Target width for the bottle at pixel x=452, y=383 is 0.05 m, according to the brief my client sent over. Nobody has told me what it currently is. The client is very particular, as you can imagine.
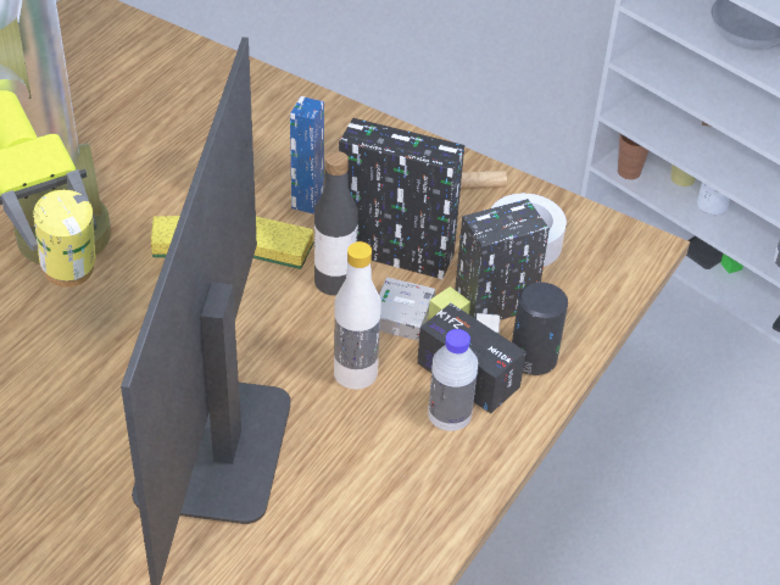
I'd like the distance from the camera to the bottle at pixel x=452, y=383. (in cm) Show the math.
Actual size ~ 5.6 cm
Endpoints: (432, 377), (475, 382)
Size in the image = sqrt((475 - 432)**2 + (382 - 377)**2) = 43 px
Focal length ~ 1410 px
Depth = focal length * actual size / size in the image = 1410 * 5.6 / 43 = 183.6 cm
